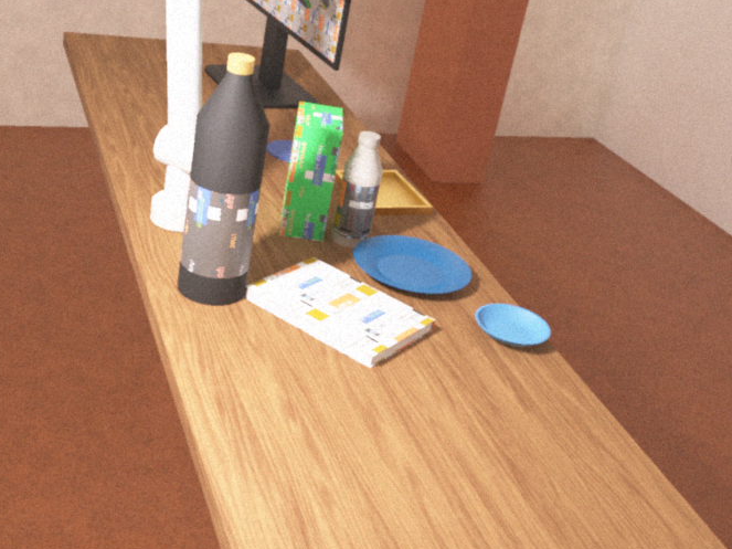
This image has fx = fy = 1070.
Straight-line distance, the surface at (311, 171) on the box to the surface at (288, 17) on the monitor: 568 millimeters.
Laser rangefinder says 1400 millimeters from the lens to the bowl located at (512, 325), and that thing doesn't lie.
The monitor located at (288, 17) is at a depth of 1915 millimeters.
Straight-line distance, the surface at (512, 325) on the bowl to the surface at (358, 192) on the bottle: 282 millimeters.
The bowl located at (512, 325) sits 1400 millimeters from the camera.
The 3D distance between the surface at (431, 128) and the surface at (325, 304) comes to 2784 millimeters.
